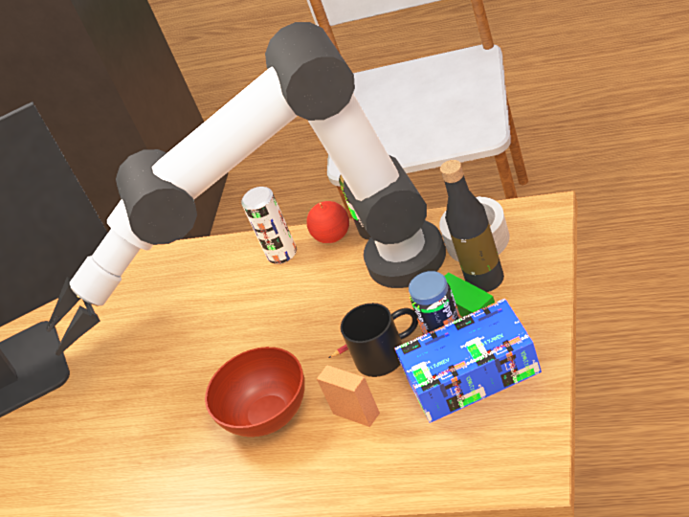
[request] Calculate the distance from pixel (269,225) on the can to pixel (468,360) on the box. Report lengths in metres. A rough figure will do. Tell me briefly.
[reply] About 0.5 metres.
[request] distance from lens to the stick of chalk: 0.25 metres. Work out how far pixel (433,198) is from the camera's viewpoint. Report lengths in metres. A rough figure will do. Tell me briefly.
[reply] It's about 3.5 metres away.
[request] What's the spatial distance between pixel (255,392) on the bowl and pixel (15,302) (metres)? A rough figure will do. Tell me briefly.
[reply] The distance is about 0.4 metres.
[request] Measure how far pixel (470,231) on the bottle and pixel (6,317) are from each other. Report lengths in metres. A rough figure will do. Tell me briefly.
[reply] I'd say 0.8 metres.
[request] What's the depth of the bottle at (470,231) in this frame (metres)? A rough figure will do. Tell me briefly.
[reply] The camera is 1.8 metres from the bottle at (470,231).
